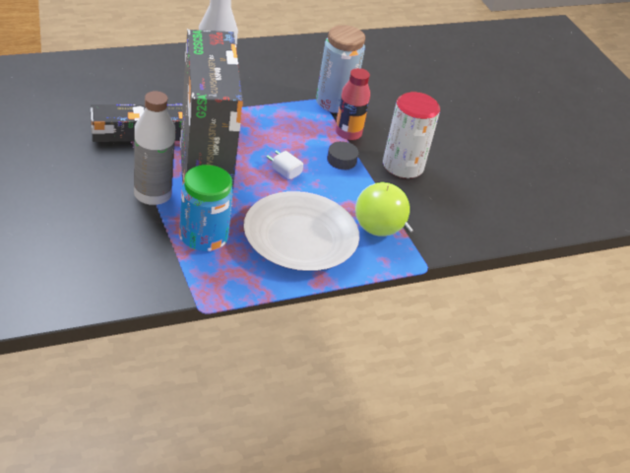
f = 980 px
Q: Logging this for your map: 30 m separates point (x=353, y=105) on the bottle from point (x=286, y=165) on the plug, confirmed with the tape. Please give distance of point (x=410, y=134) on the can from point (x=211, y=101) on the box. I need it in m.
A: 0.35 m
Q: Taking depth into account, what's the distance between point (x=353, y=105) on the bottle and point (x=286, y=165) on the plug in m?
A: 30 m can't be right. It looks like about 0.16 m.
